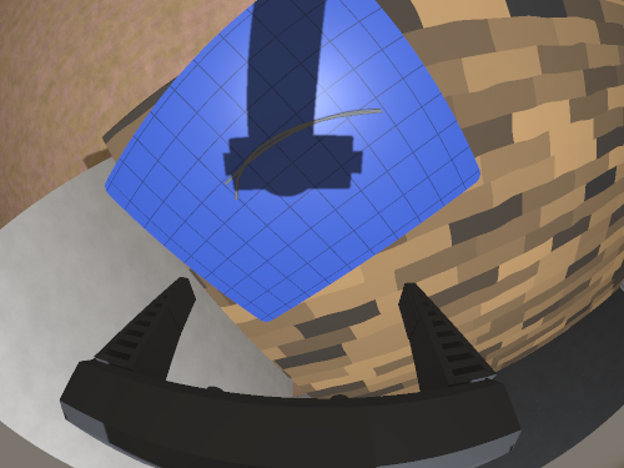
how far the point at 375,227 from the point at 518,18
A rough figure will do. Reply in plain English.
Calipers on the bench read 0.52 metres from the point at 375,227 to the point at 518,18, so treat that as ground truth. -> Measured in 3D, the distance from the point at 375,227 to the point at 518,18 is 0.52 metres.
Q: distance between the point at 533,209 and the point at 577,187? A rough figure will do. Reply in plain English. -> A string stretched from the point at 533,209 to the point at 577,187 would measure 0.19 metres.
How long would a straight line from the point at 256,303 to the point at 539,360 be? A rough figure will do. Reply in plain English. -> The direct distance between the point at 256,303 and the point at 539,360 works out to 1.28 metres.
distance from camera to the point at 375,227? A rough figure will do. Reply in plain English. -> The z-distance from the camera to the point at 375,227 is 0.49 metres.
